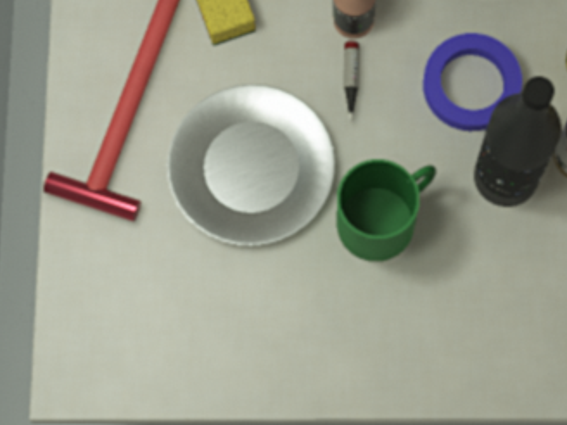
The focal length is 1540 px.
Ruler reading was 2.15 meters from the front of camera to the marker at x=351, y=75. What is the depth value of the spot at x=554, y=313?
2.08 meters.
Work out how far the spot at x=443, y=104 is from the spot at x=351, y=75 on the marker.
0.13 meters.
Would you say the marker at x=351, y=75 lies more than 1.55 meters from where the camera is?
Yes.
